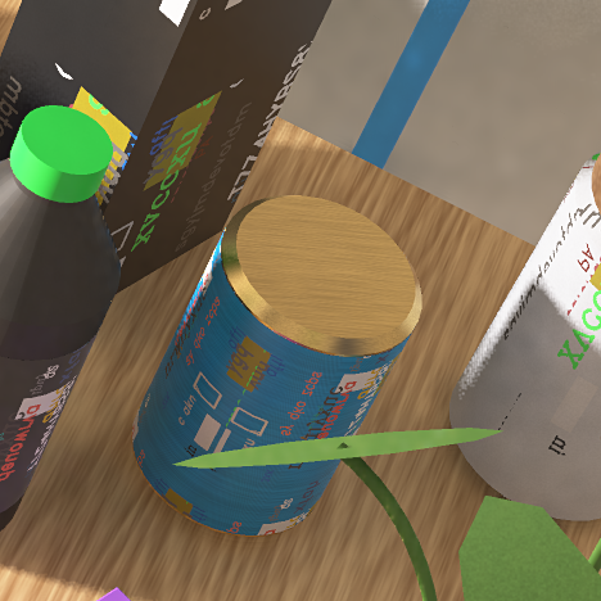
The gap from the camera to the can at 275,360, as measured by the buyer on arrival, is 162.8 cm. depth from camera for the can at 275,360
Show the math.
Depth = 162.8 cm (as stated)
There's nothing to calculate: the depth is 162.8 cm.
